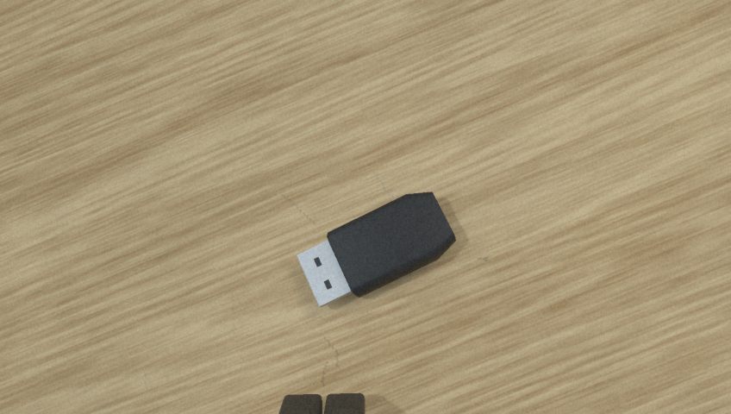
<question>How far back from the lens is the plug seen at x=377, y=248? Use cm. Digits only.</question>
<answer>16.3</answer>
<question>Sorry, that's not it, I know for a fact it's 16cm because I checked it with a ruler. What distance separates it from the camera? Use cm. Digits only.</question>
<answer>16</answer>
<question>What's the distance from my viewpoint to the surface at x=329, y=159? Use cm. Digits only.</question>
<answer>17.6</answer>
